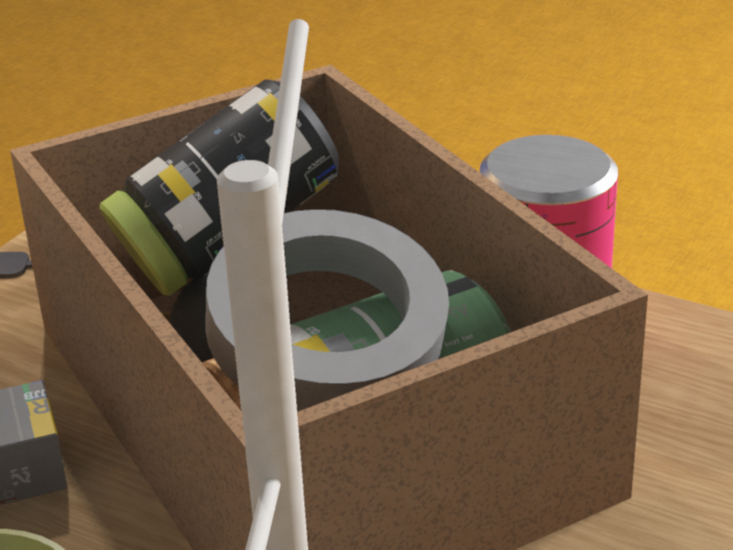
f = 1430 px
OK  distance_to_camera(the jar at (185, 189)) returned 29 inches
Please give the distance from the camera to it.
29 inches.
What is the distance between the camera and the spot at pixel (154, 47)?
Approx. 114 inches.
